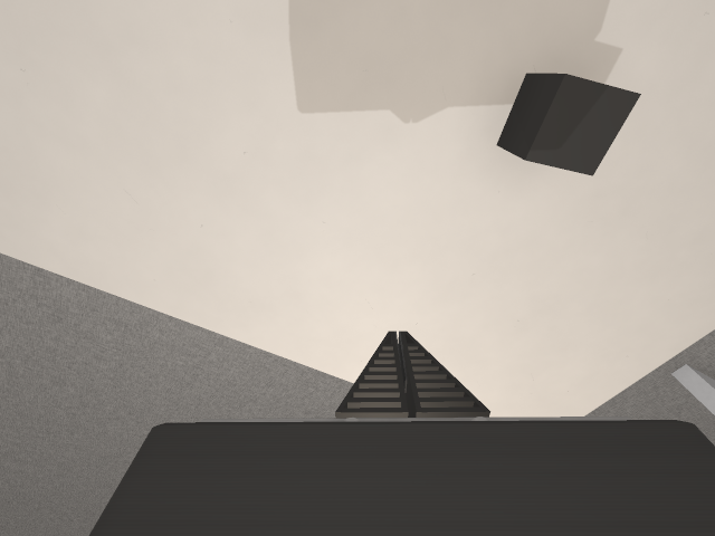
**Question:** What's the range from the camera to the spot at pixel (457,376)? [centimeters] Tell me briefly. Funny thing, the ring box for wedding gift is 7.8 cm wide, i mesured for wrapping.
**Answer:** Somewhere near 36.8 cm.

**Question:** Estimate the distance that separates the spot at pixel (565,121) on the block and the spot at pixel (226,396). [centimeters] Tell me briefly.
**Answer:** Just about 184 cm.

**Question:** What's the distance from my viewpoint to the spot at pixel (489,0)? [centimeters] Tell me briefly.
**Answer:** Roughly 19.4 cm.

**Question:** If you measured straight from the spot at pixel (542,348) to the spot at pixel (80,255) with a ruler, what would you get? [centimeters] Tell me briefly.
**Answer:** Estimated: 45.3 cm.

